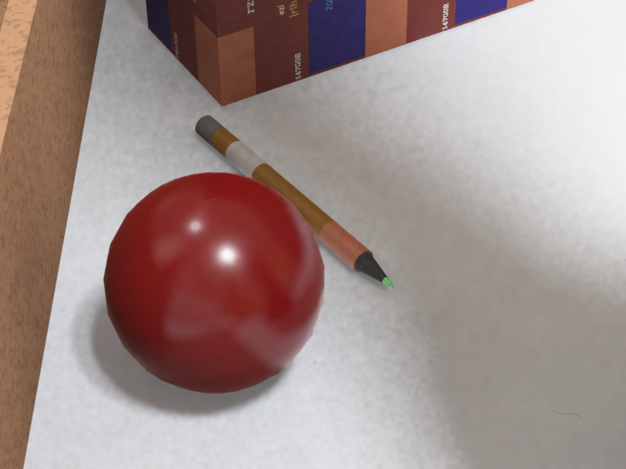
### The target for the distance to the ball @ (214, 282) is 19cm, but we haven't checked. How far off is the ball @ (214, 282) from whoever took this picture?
around 36.7cm

